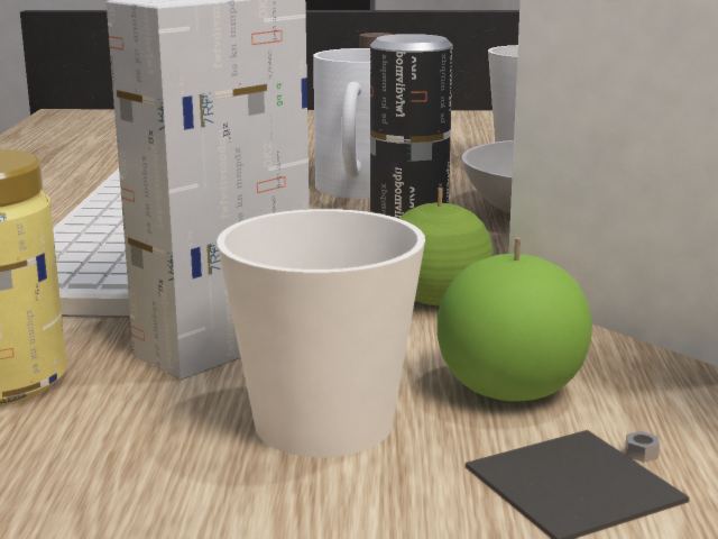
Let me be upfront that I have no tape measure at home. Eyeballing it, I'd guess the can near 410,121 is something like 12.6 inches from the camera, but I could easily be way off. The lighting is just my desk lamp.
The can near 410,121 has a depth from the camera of 27.2 inches.
